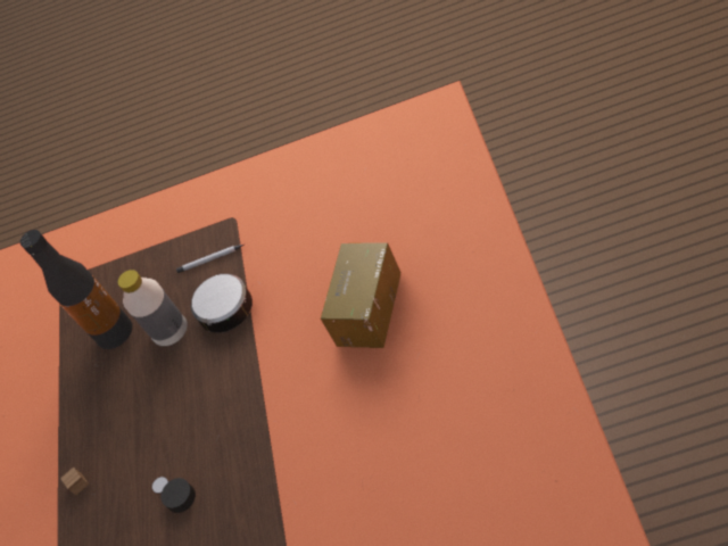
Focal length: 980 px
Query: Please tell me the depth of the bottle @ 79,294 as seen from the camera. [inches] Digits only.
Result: 53.4
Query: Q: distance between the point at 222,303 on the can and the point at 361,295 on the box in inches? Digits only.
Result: 8.9
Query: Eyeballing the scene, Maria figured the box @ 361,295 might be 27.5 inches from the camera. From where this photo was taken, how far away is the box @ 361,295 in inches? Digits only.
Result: 50.6
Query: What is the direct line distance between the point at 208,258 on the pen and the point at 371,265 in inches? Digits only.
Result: 12.1
